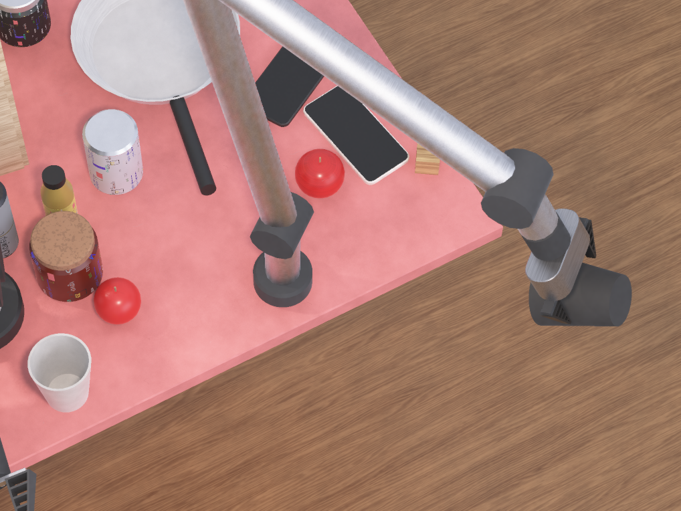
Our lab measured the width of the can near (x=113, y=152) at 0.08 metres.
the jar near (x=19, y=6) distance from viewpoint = 2.99 metres
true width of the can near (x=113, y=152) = 0.08 metres
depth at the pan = 3.07 metres
